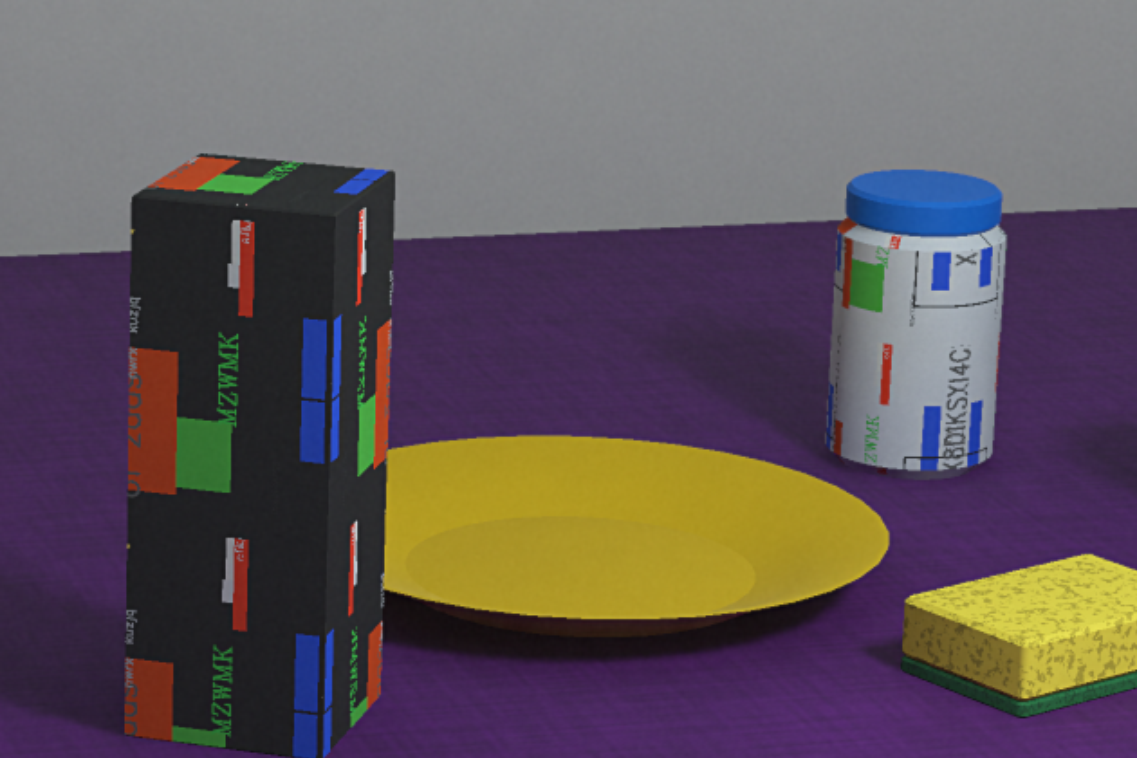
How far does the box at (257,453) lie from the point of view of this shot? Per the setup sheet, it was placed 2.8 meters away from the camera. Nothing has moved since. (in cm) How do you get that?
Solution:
Depth = 280.0 cm (your figure)
So the depth is 280.0 cm.
